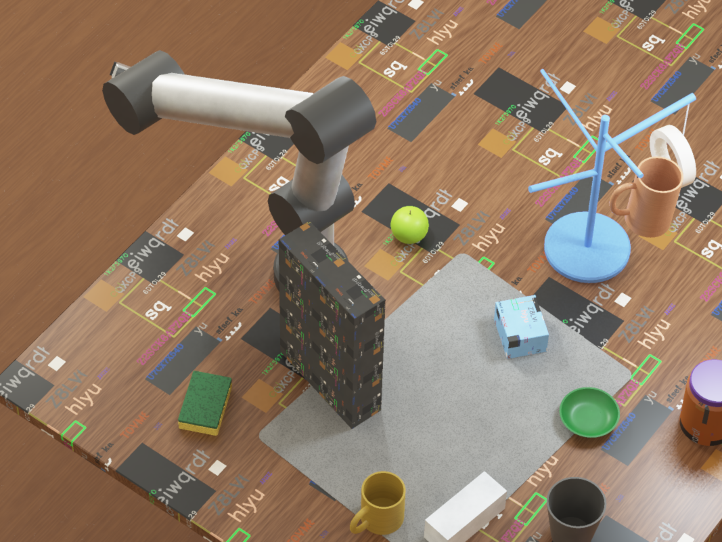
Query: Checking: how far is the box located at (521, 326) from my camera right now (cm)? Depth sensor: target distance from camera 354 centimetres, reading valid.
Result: 354 centimetres
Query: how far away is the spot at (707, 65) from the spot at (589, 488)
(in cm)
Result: approximately 83 centimetres
